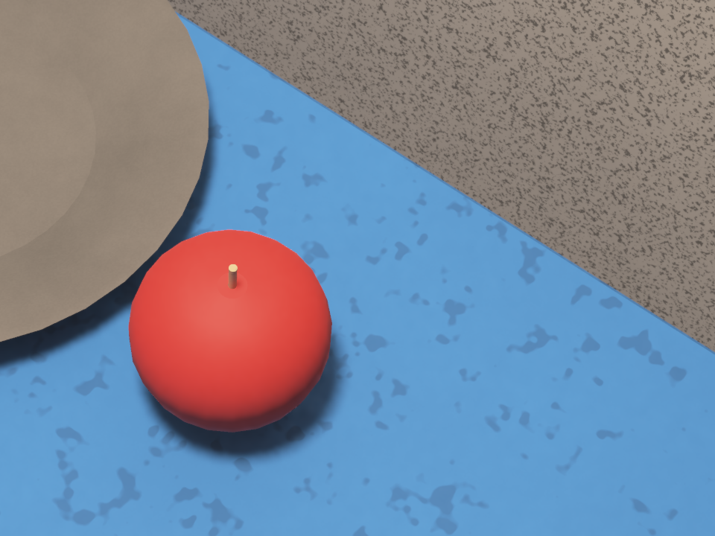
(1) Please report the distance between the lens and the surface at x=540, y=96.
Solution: 866 mm
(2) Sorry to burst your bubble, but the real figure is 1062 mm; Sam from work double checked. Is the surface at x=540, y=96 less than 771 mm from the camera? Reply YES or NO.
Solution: NO
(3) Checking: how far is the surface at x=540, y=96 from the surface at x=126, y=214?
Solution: 390 mm
